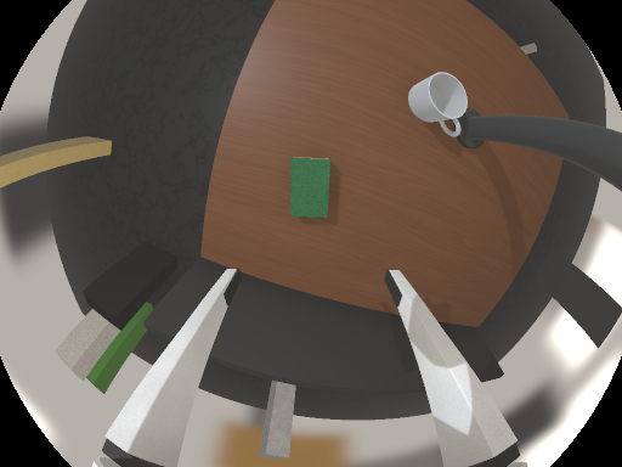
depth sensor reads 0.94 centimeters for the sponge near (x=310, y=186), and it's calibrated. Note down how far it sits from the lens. That 0.94 centimeters doesn't fit this picture. I'd estimate 36.4 centimeters.
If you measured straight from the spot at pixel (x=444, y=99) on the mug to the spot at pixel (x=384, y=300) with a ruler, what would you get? around 50.2 centimeters
